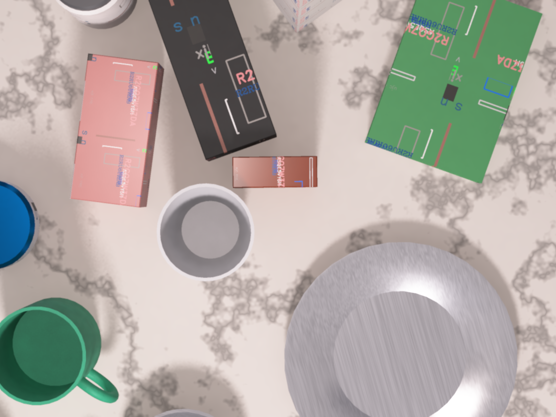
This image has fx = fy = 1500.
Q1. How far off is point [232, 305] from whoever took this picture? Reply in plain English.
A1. The camera is 5 feet from point [232, 305].

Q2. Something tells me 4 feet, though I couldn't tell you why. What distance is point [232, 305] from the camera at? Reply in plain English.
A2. I'd estimate 5 feet.

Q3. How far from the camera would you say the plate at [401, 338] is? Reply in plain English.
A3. The depth is 5 feet.

